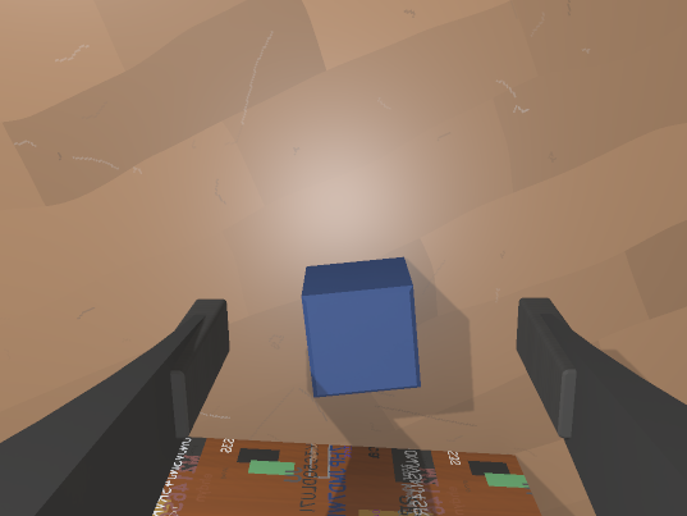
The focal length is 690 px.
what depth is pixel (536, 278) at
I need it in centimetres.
20.6 centimeters
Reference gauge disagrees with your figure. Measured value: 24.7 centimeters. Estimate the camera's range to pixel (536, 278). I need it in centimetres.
24.7 centimeters
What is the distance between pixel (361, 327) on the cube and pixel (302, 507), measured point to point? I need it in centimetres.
6.4 centimeters
